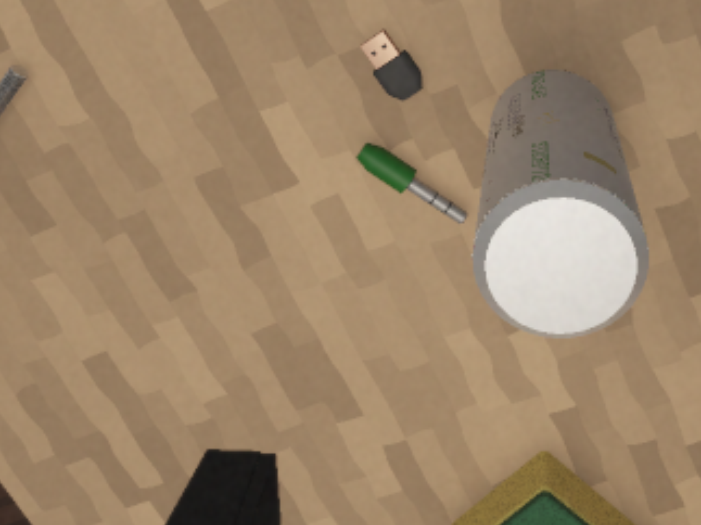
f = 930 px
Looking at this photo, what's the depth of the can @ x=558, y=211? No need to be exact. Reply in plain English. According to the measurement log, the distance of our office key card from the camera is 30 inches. That's 10 inches.
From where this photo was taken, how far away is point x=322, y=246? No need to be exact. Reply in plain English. Looks like 17 inches.
